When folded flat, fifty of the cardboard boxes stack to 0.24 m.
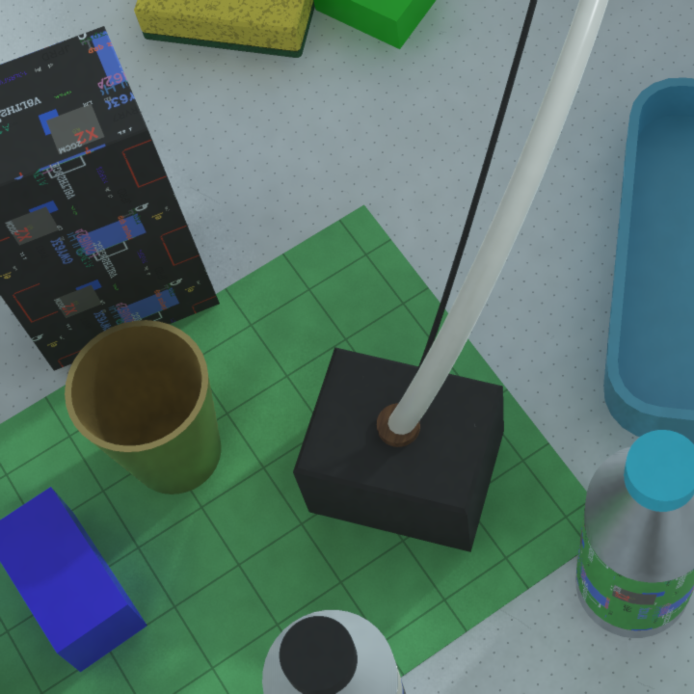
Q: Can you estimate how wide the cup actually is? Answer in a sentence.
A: I'd say 0.065 m.
